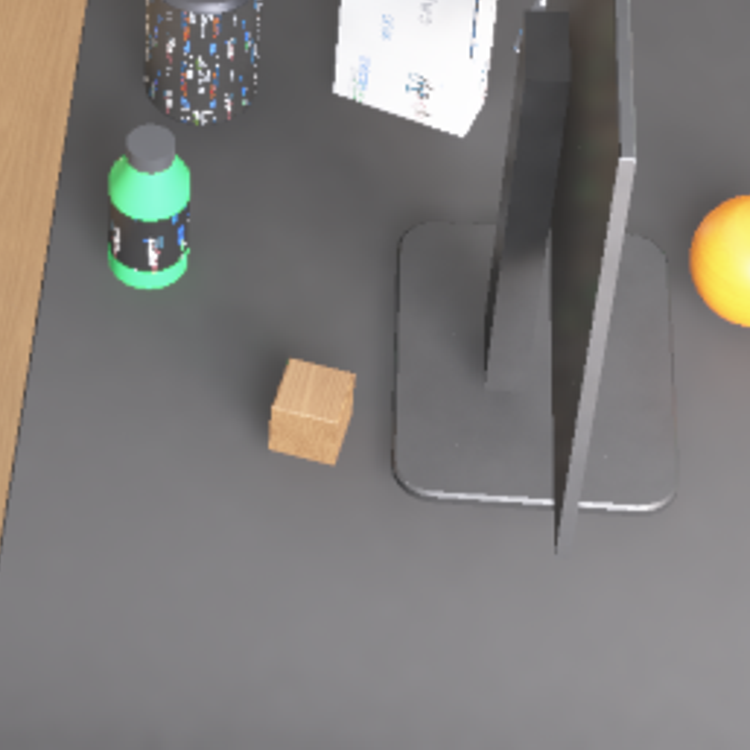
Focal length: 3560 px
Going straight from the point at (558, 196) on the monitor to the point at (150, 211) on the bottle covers 28cm.
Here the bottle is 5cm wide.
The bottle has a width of 5cm.
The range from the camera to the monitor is 208cm.
